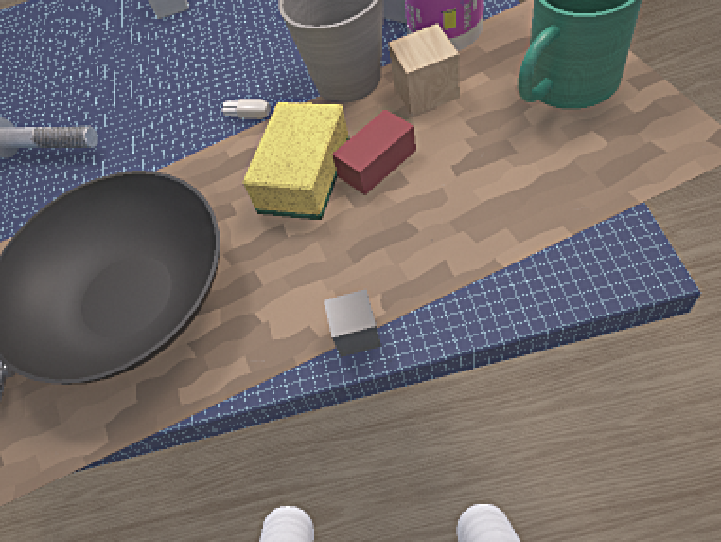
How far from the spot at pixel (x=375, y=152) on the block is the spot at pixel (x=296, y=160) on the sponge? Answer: 63 mm
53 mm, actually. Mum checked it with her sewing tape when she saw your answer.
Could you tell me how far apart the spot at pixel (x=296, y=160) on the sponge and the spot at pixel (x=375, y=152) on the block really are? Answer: 53 mm
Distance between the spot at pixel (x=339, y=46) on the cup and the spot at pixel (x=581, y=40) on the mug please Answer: 154 mm
